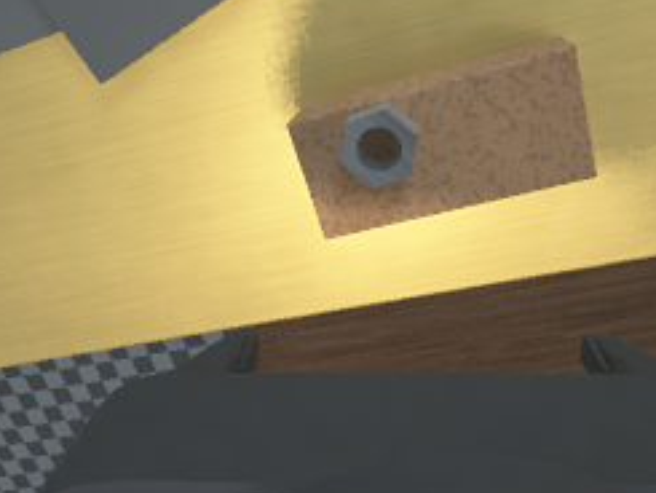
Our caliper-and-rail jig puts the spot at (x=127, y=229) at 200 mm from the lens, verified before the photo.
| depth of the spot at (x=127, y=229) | 200 mm |
